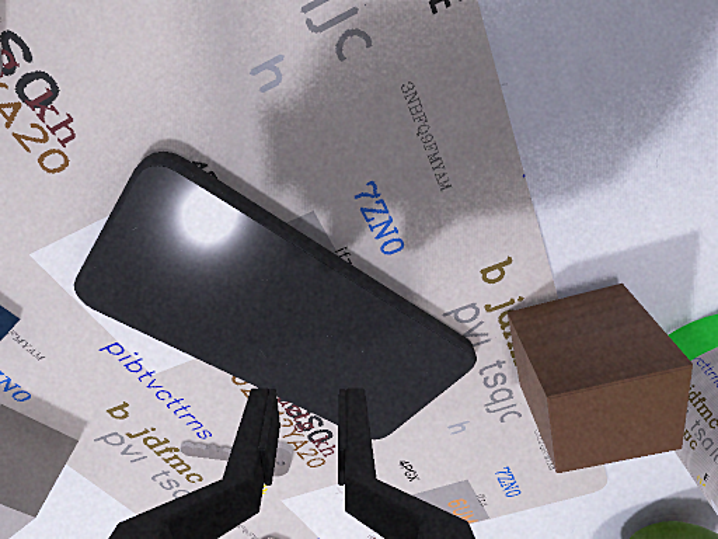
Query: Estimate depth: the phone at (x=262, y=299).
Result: 6.4in
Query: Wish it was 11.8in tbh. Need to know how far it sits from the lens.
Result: 6.4in
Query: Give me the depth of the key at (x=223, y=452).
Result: 8.6in
